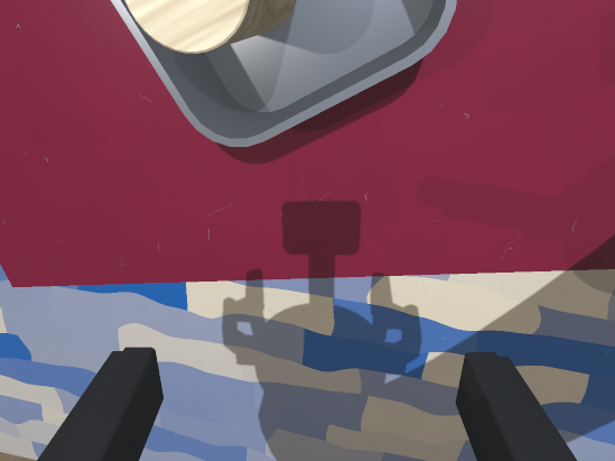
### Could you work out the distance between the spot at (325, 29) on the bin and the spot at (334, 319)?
17.7 centimeters

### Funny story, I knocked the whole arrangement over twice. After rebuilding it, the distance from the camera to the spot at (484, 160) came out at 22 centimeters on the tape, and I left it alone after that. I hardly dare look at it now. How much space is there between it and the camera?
It's 22 centimeters, as stated.

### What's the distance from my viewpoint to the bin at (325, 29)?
The camera is 19.9 centimeters from the bin at (325, 29).

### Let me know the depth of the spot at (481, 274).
The depth is 25.2 centimeters.

